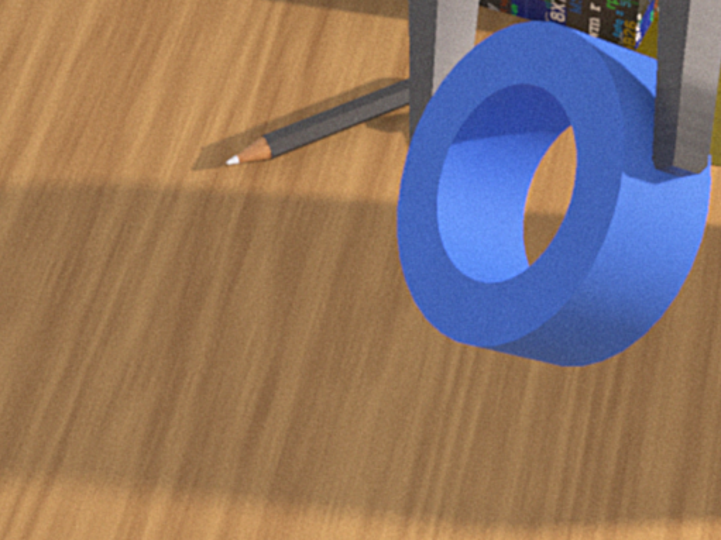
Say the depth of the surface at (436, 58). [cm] 37.4
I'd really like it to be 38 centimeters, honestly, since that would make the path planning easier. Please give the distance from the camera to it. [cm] 37.4
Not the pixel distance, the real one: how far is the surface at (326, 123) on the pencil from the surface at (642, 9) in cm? 13
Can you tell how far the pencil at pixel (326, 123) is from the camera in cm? 81.3
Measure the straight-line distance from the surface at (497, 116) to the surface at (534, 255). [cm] 42.1
